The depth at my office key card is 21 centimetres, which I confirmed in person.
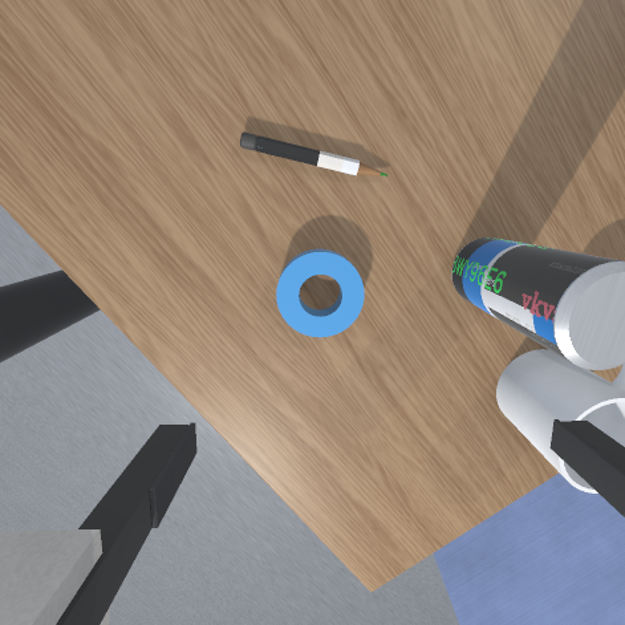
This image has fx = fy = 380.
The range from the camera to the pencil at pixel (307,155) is 26 centimetres.
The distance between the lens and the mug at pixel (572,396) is 25 centimetres.
